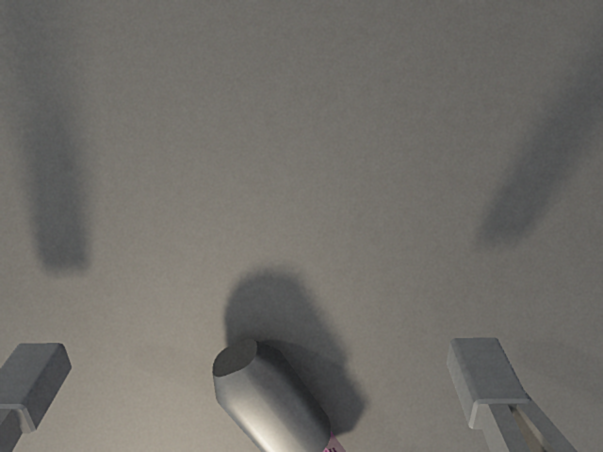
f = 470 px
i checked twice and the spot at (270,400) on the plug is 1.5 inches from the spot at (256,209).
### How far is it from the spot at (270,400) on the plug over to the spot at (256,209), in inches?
1.5 inches

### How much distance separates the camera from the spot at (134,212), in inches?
3.3 inches

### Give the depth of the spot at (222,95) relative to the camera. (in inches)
2.9 inches

